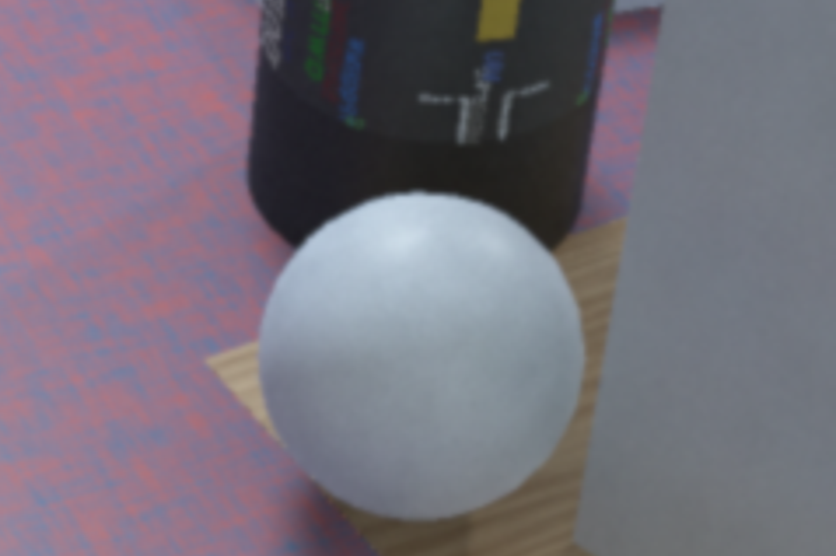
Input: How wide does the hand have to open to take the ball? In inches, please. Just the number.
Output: 2.6
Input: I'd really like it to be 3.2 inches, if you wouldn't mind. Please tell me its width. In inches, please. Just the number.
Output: 2.6
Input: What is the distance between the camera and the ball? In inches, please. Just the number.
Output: 37.7
